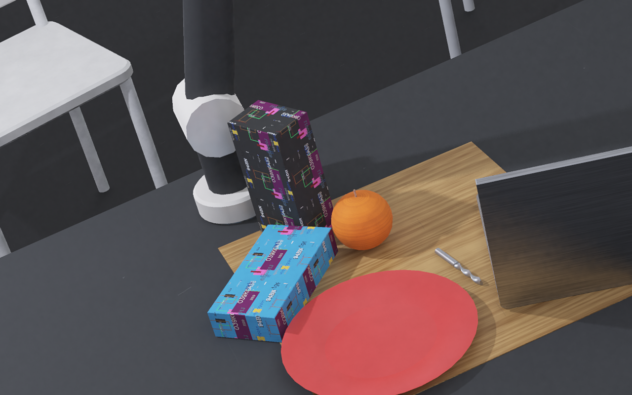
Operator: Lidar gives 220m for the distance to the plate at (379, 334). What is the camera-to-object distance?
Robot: That 220m doesn't fit this picture. I'd estimate 1.59m.
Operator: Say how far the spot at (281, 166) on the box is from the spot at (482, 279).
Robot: It comes to 0.28m.
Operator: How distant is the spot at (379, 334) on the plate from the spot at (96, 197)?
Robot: Straight line: 1.96m.
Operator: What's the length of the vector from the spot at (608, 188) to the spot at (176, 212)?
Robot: Roughly 0.69m.
